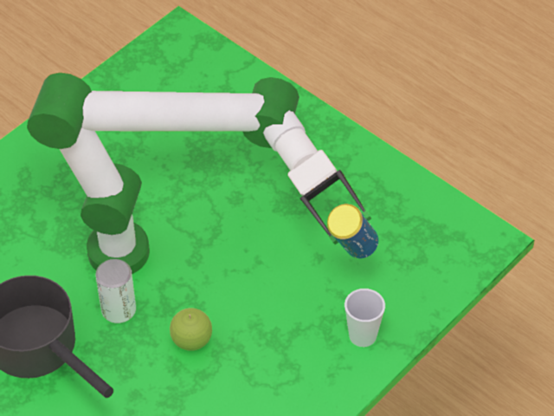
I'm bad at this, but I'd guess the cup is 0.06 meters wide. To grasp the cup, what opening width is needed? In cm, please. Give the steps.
Depth ≈ 292.0 cm
Edges: (346, 317), (381, 317)
Size in pixels = 381 − 346 = 35 px
Focal length ≈ 1600 px
Real size = depth × size in pixels / focal length = 292.0 × 35 / 1600 = 6.4 cm
